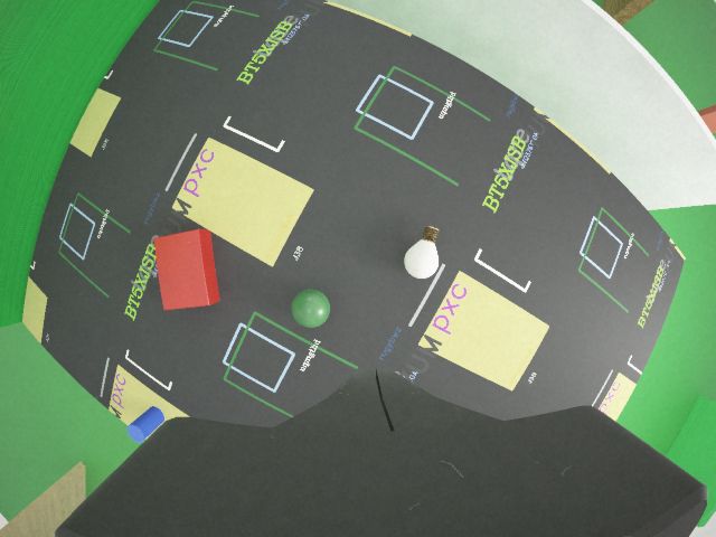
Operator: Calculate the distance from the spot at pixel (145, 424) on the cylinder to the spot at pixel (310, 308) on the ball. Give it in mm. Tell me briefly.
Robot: About 295 mm.
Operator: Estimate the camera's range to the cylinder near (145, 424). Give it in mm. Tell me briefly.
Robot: Depth: 331 mm.
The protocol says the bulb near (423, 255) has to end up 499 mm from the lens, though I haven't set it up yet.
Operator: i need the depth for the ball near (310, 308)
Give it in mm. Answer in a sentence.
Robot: The ball near (310, 308) sits about 327 mm away.
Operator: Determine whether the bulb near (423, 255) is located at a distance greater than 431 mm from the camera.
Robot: No
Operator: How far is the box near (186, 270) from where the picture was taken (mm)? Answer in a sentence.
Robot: It's roughly 332 mm from the lens.
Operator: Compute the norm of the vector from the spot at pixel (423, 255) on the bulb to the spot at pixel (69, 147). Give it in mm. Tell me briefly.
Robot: ~578 mm
